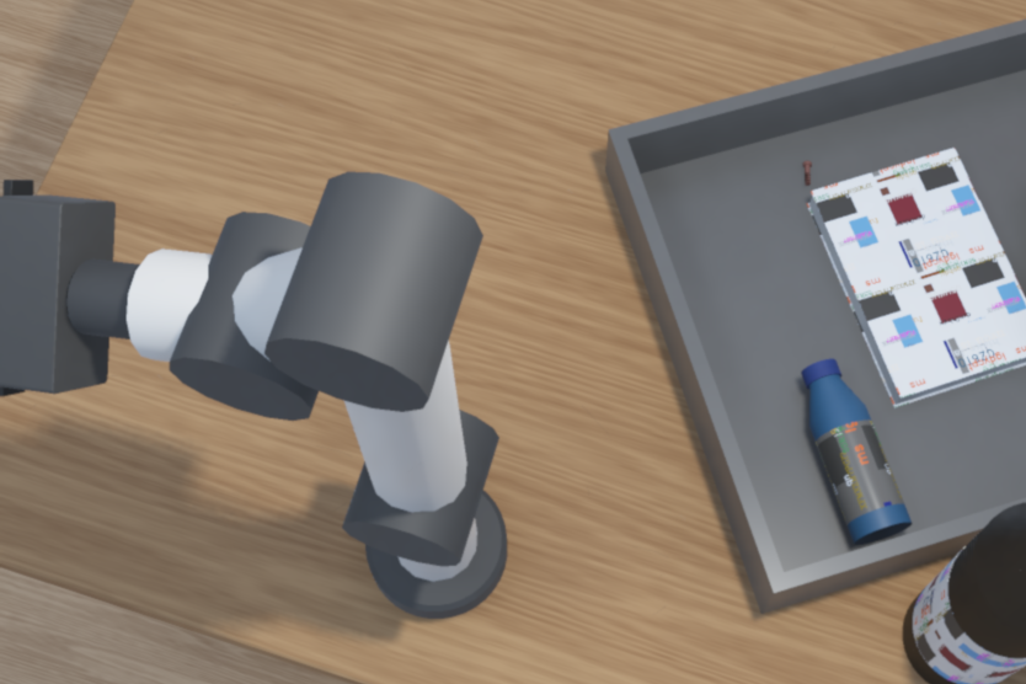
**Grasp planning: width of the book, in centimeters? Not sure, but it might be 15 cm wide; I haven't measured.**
14 cm.

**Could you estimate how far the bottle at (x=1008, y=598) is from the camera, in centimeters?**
103 cm.

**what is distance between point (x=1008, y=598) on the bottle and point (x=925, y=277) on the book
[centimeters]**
38 cm.

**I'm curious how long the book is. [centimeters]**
20 cm.

